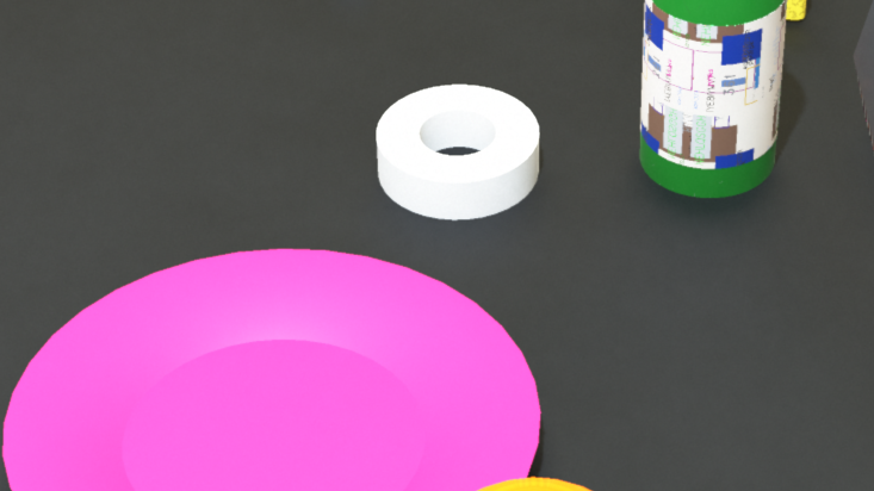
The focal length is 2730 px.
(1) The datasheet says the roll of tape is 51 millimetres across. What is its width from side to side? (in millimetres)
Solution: 51 millimetres, going by the figure you gave.
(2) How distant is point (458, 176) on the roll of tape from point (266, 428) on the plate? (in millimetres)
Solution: 117 millimetres
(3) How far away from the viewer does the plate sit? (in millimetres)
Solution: It's 789 millimetres away.
